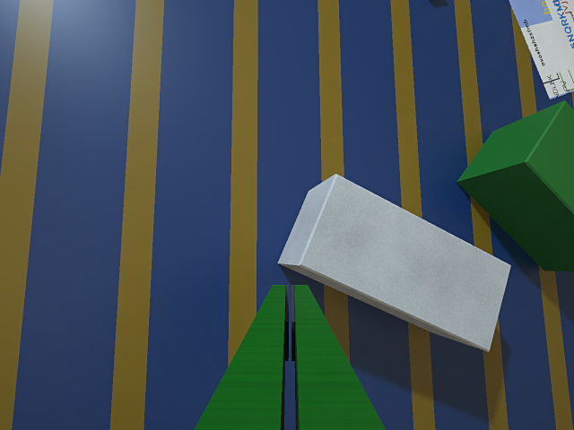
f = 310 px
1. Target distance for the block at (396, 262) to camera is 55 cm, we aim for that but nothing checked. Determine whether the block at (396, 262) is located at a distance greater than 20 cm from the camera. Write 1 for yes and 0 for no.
0
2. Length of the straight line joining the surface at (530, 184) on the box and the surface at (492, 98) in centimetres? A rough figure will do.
8
